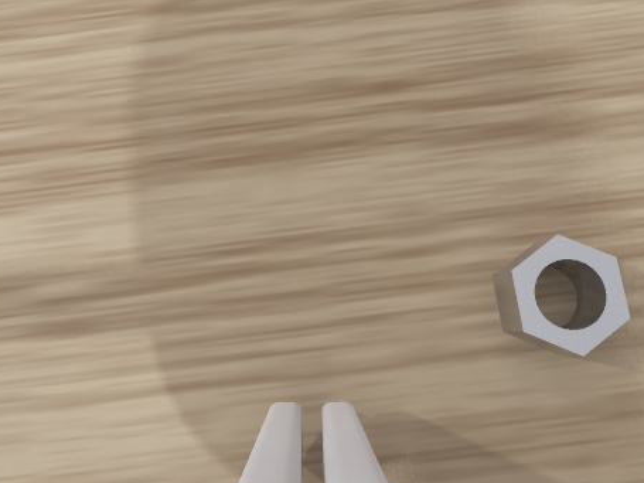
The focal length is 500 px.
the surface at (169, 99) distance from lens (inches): 4.3
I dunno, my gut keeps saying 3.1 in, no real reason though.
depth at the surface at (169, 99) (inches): 4.3
